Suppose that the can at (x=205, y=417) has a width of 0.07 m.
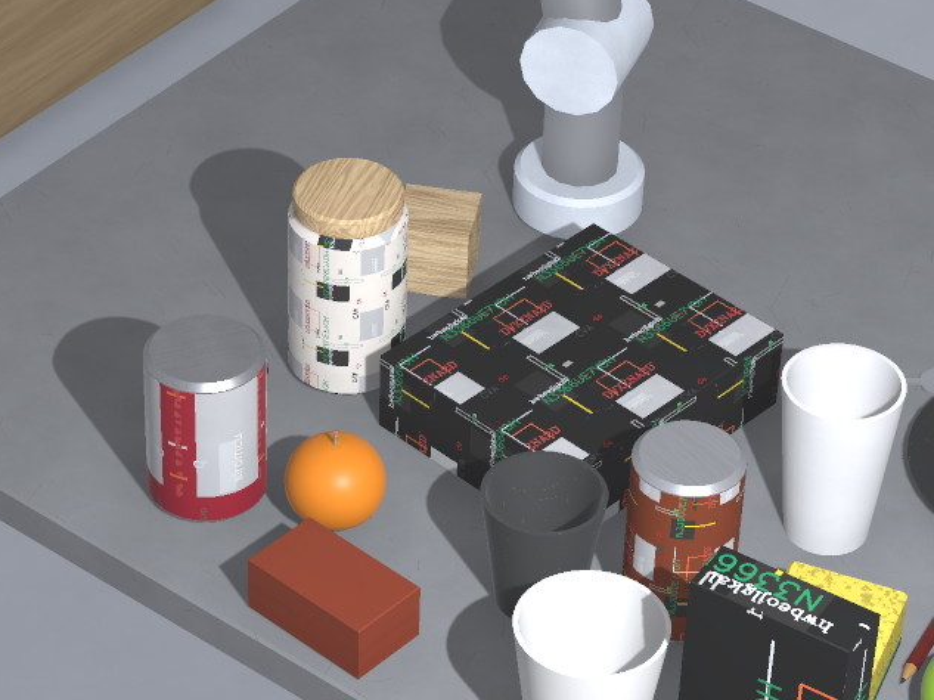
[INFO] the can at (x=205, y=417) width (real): 0.07 m
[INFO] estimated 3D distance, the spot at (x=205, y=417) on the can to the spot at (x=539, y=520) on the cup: 0.2 m
